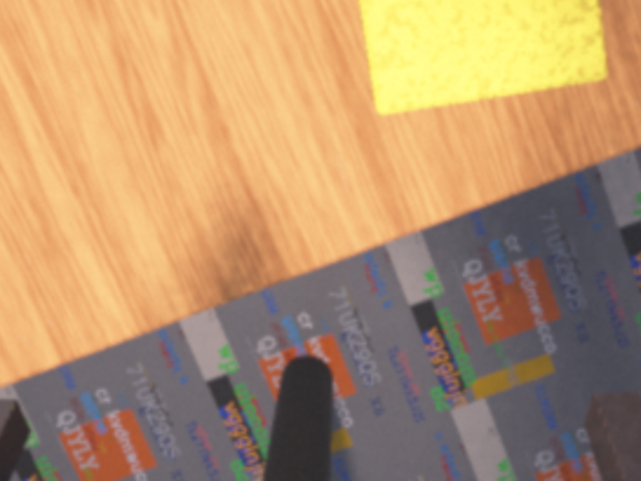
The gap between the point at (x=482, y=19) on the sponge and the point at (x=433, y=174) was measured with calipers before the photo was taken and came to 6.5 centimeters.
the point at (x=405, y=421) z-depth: 112.9 centimeters.
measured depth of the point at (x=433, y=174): 25.4 centimeters.
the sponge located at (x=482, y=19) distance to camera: 21.2 centimeters.
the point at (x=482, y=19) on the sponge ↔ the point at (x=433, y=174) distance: 6.5 centimeters.
